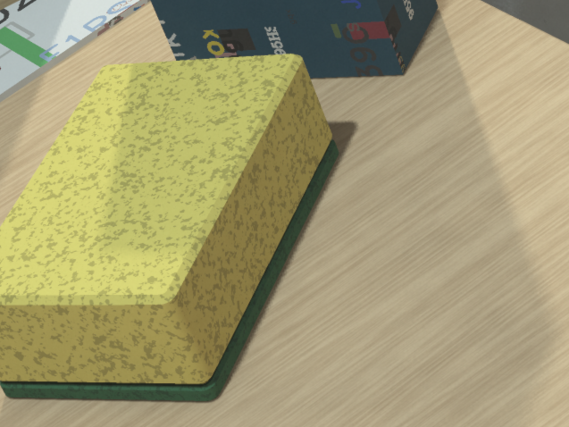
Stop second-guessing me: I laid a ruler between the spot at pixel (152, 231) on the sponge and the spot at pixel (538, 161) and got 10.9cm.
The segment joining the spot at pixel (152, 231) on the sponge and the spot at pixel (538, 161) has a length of 10.9cm.
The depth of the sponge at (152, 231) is 56.9cm.
